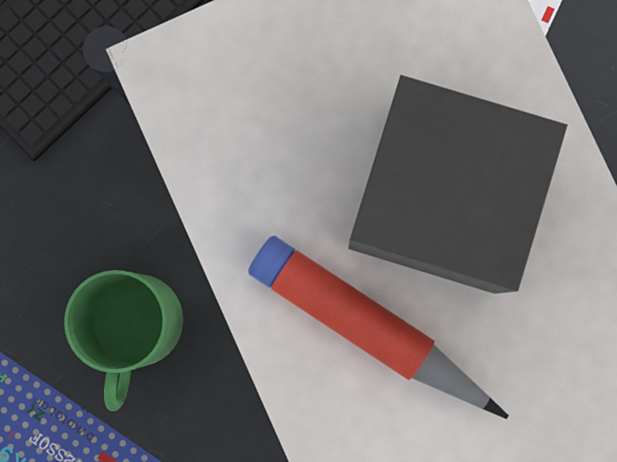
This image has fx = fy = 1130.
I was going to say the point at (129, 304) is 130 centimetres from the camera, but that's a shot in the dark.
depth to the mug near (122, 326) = 105 centimetres
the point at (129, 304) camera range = 105 centimetres
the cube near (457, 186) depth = 38 centimetres
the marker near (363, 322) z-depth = 42 centimetres
